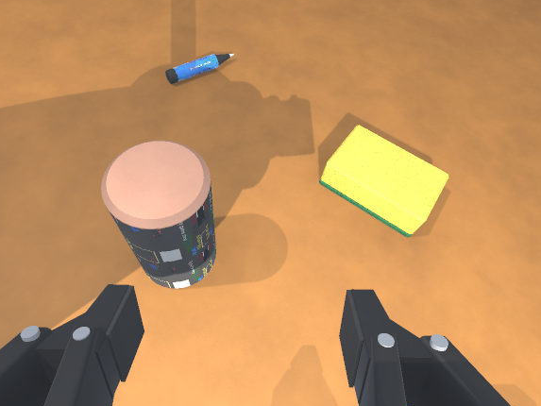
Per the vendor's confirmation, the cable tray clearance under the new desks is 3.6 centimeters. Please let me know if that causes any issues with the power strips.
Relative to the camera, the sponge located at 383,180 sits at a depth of 34 centimeters.
